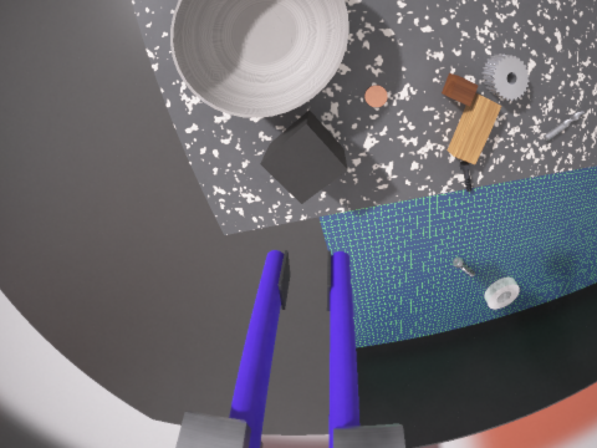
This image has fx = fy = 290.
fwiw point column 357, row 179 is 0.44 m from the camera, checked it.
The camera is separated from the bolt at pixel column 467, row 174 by 0.401 m.
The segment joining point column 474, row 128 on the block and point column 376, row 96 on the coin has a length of 0.151 m.
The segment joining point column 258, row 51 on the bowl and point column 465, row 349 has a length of 0.846 m.
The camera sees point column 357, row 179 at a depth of 0.44 m.
